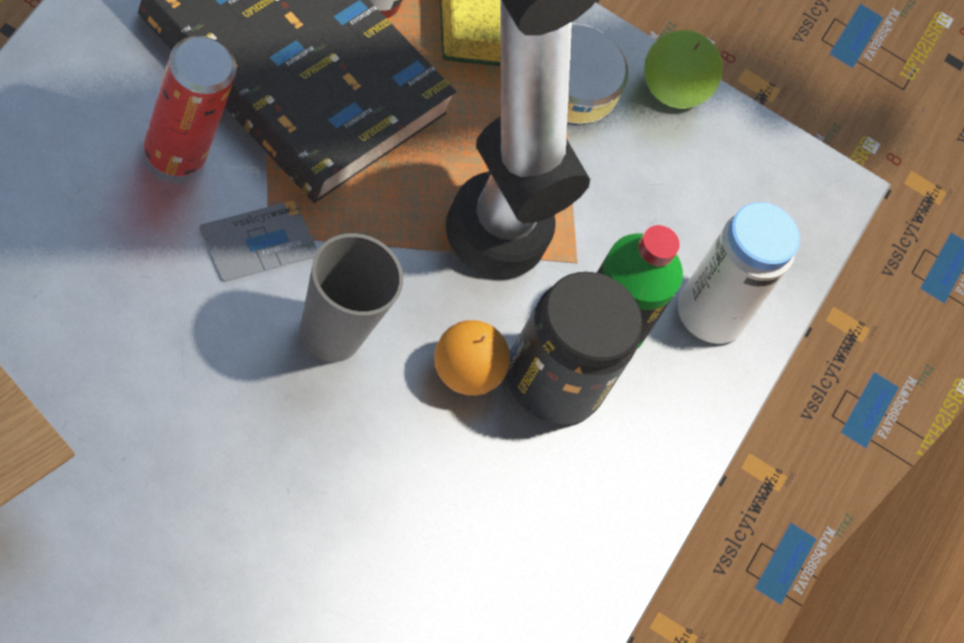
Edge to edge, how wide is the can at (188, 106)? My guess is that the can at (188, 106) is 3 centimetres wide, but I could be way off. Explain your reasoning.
Depth ≈ 224.6 cm
Edge pixels: (157, 96), (220, 117)
Apparent span = √((220 - 157)² + (117 - 96)²) = 66 px
Focal length ≈ 2850 px
True span = depth · apparent span / focal length = 224.6 · 66 / 2850 = 5.2 cm
